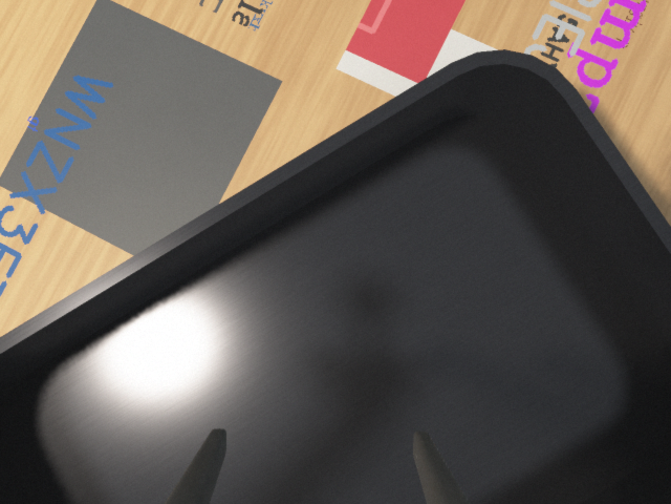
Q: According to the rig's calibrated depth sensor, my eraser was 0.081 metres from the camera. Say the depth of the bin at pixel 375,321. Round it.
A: 0.26 metres
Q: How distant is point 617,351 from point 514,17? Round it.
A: 0.17 metres
